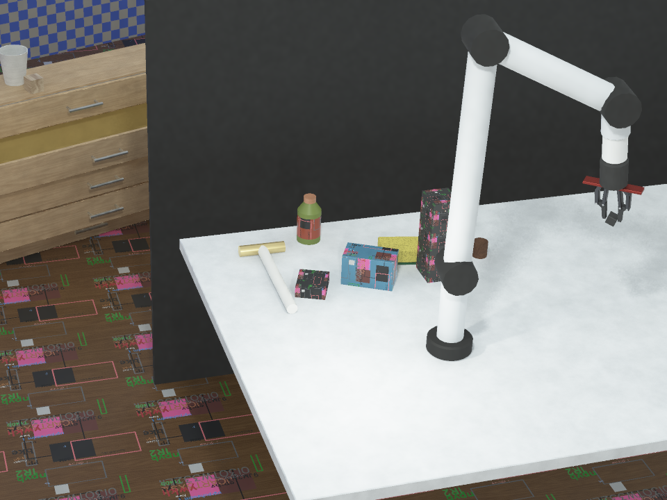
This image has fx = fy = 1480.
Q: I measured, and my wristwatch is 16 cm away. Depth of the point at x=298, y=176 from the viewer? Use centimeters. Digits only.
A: 397
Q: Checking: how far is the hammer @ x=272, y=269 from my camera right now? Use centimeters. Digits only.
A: 343
